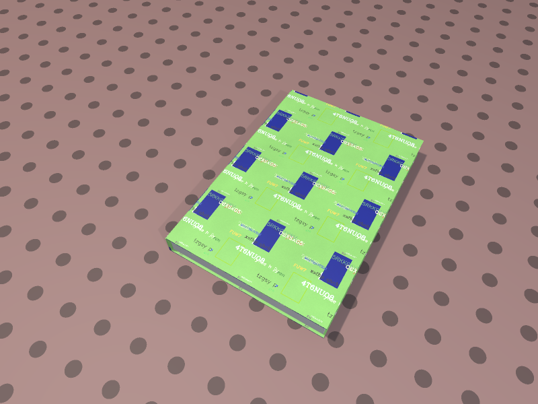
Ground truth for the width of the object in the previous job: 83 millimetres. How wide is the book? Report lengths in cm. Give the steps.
Depth ≈ 32.8 cm
Opposite edges: (228, 164), (373, 239)
Span in pixels = √((373 - 228)² + (239 - 164)²) = 163 px
Focal length ≈ 410 px
Real span = depth · span in pixels / focal length = 32.8 · 163 / 410 = 13.0 cm
